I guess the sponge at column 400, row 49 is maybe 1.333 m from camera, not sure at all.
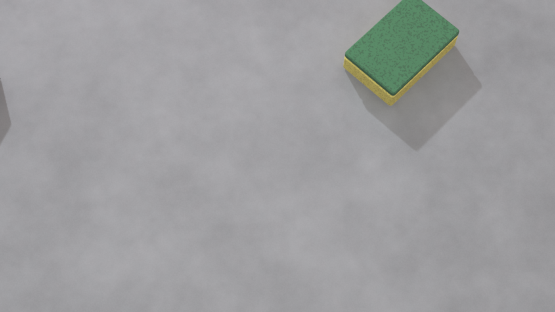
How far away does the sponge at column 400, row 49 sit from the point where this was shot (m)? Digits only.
0.908

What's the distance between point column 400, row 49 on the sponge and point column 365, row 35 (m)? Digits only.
0.033

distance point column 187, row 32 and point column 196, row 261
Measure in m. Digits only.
0.215

